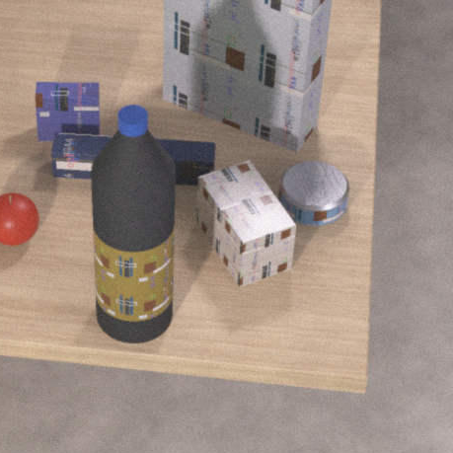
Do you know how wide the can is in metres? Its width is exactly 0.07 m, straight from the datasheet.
0.07
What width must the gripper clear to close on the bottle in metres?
0.07
